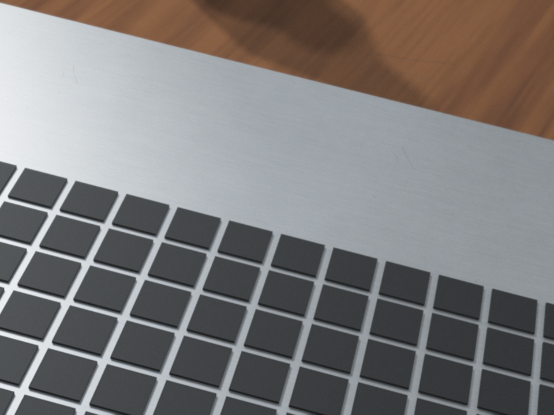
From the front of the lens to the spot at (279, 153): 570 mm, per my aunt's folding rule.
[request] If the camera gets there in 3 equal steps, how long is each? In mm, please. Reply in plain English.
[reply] That would be 190 mm.
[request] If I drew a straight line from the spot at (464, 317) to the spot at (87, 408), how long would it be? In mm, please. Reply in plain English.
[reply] Straight line: 167 mm.
